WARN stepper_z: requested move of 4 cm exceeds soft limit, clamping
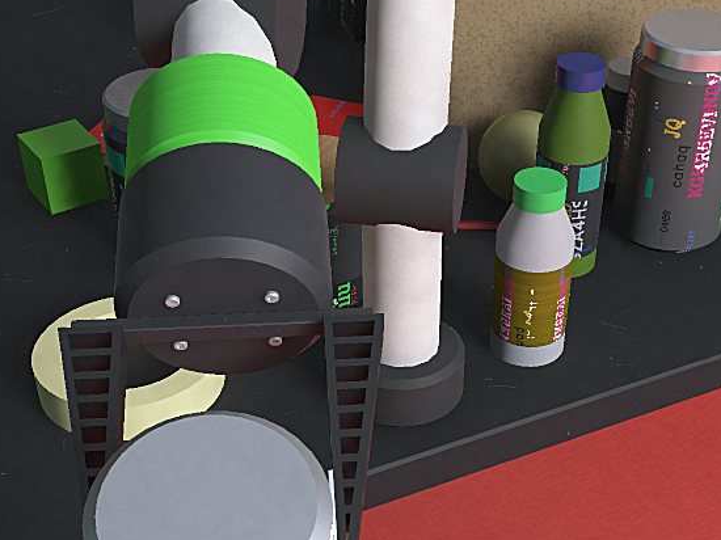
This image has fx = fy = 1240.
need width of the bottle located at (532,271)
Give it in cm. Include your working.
Distance from the camera ≈ 71.8 cm
Opposite edges: (495, 263), (570, 270)
Size in pixels = √((570 − 495)² + (270 − 263)²) = 75 px
True size = distance from the camera × size in pixels / focal length = 71.8 × 75 / 1240 = 4.3 cm
